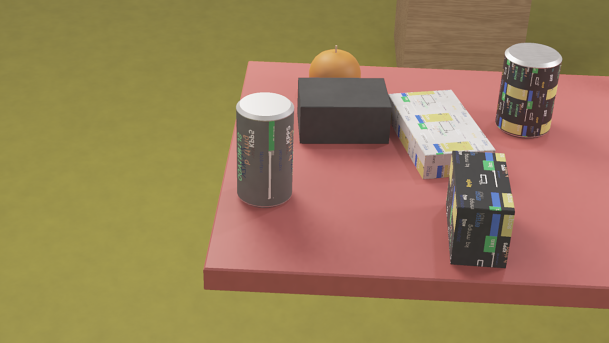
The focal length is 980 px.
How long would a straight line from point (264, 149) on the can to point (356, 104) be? About 205 mm
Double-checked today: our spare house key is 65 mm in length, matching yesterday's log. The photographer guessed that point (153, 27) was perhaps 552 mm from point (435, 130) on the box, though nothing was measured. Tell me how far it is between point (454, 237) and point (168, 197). About 1542 mm
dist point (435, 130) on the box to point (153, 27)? About 2343 mm
